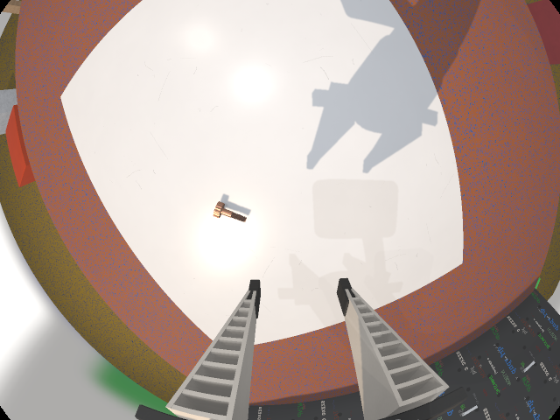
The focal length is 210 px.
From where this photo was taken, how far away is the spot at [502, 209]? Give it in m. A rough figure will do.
0.18 m

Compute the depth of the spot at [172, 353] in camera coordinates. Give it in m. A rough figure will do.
0.32 m

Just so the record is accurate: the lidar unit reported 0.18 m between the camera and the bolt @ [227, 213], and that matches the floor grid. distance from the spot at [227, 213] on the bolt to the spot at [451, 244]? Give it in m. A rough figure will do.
0.25 m

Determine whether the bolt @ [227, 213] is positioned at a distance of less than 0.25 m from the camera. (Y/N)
Y

